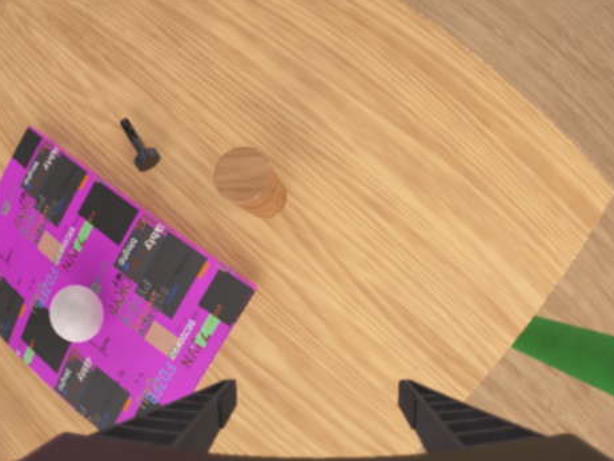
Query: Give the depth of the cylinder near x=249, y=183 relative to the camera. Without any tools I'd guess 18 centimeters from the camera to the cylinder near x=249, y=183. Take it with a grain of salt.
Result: 20.7 centimeters.
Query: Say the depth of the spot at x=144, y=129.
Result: 29.3 centimeters.
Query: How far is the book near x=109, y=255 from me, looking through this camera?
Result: 27.2 centimeters.
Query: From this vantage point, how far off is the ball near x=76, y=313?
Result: 23.4 centimeters.
